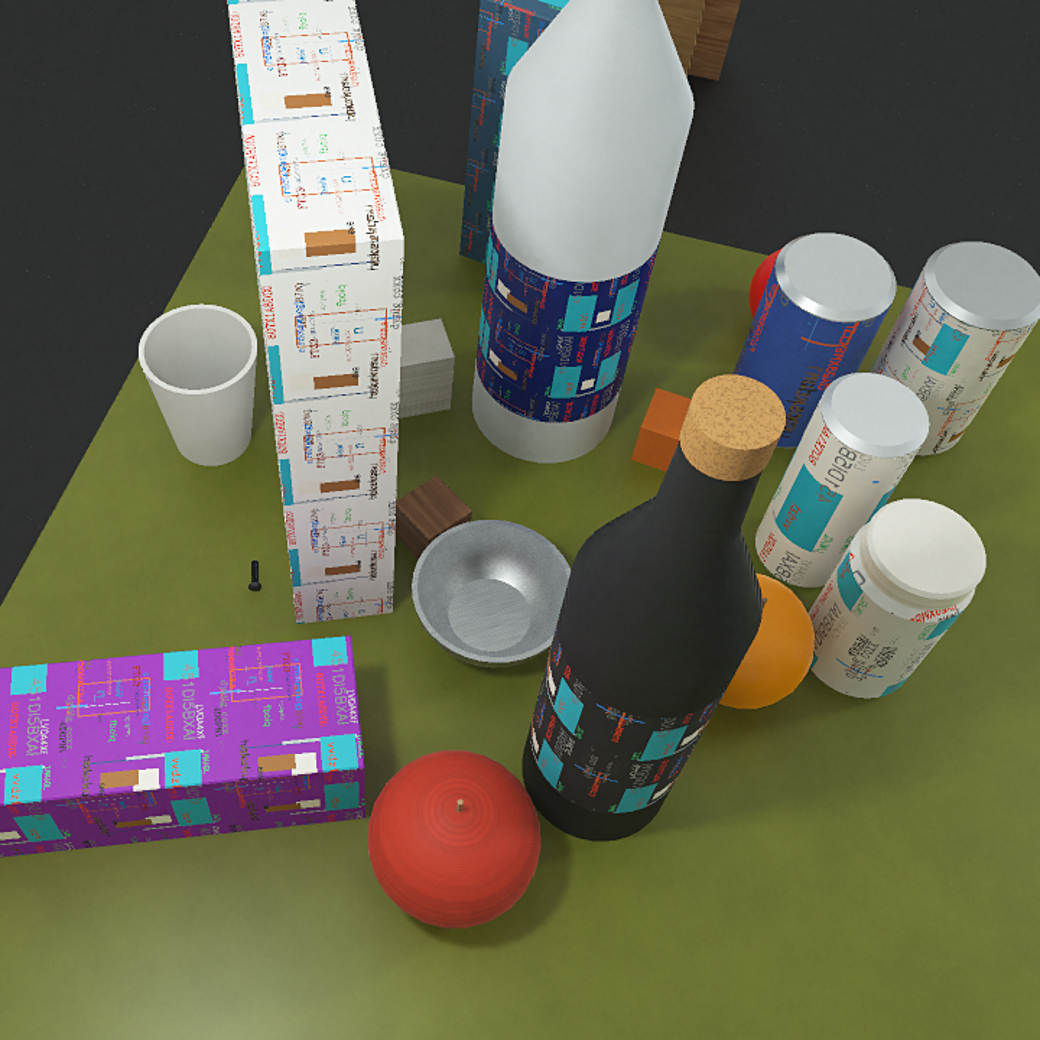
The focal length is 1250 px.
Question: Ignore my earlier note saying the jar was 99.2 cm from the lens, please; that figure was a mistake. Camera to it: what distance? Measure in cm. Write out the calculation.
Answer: Actual span ≈ 5.9 cm
Edges: (838, 563), (944, 633)
Span in the image = √((944 - 838)² + (633 - 563)²) = 127 px
Depth = focal length · actual span / span in the image = 1250 · 5.9 / 127 = 58.1 cm
